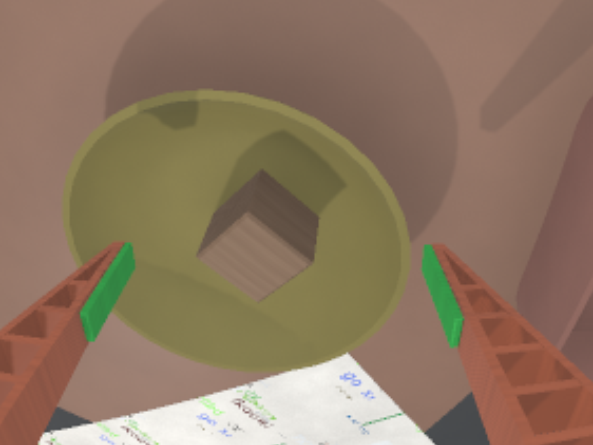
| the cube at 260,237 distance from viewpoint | 168 mm |
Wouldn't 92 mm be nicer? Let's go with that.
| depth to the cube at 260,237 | 168 mm |
